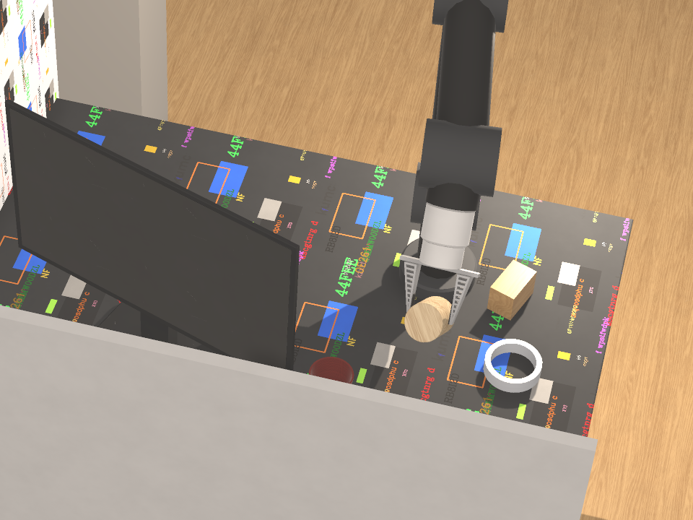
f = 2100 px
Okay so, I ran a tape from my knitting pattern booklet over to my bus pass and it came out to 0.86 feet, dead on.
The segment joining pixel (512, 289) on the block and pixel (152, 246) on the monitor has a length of 2.1 feet.
